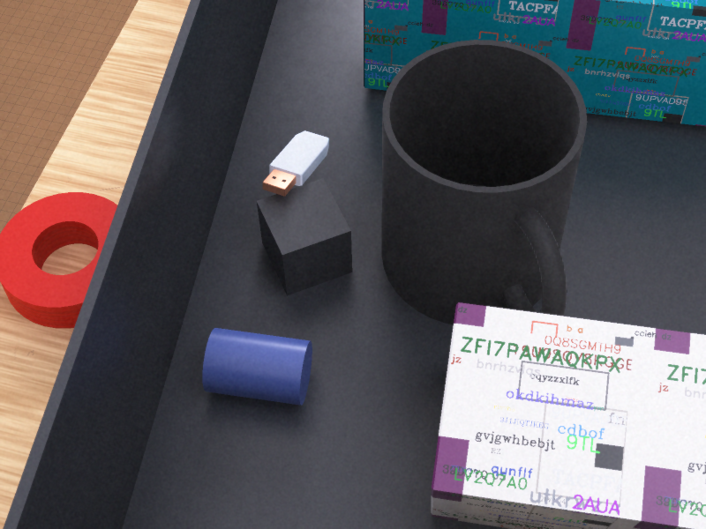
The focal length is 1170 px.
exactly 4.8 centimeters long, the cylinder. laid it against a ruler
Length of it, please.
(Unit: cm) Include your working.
Physical span = 4.8 cm (as stated)
There's nothing to calculate: the length is 4.8 cm.
